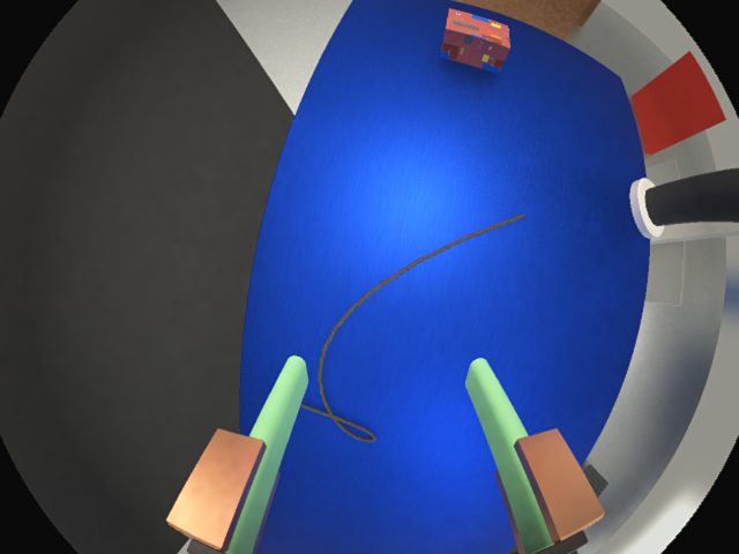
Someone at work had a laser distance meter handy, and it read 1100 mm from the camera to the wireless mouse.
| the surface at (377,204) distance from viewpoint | 239 mm |
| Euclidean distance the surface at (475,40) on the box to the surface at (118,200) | 570 mm |
